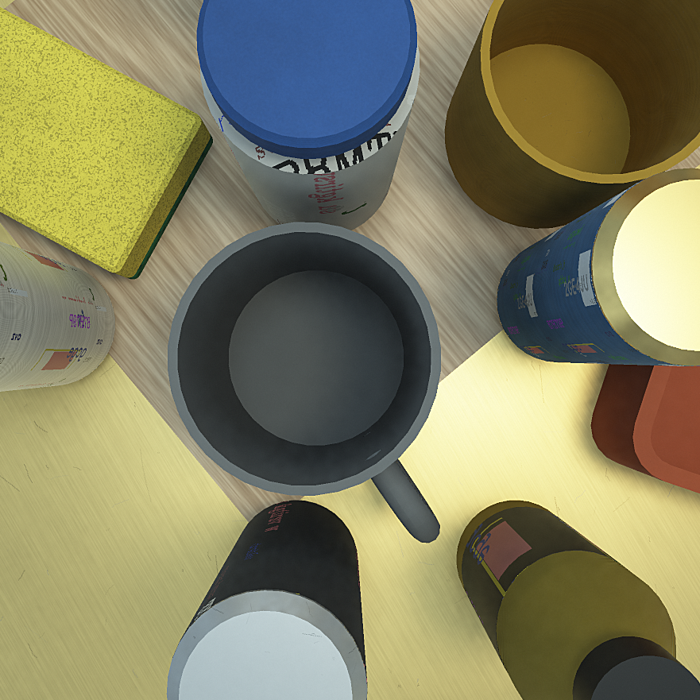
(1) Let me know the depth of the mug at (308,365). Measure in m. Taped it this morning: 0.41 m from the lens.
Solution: 0.41 m, going by the figure you gave.
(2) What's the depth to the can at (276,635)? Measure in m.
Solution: The depth is 0.246 m.
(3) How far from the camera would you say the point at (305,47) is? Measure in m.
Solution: Depth: 0.242 m.
